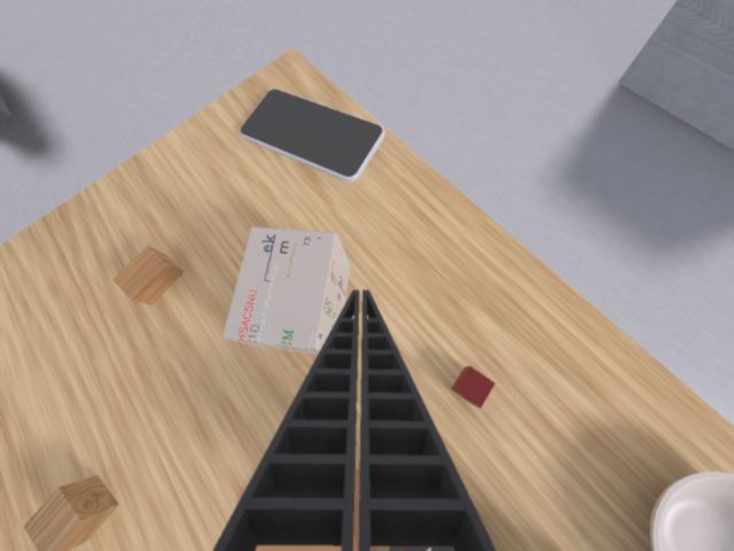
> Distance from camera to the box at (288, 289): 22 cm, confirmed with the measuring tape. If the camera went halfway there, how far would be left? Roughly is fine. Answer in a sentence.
That comes to 11 cm.
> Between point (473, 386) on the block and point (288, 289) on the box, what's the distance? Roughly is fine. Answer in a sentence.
I get 15 cm.
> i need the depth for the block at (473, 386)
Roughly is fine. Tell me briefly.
23 cm from the camera.
